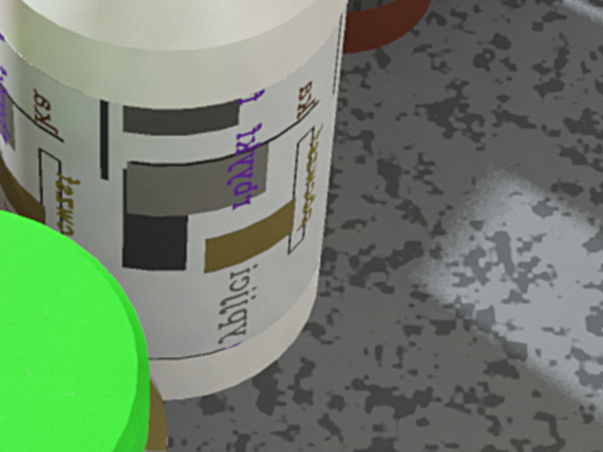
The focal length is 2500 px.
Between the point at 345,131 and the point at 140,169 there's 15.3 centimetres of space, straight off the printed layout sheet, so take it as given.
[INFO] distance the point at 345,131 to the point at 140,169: 15.3 centimetres
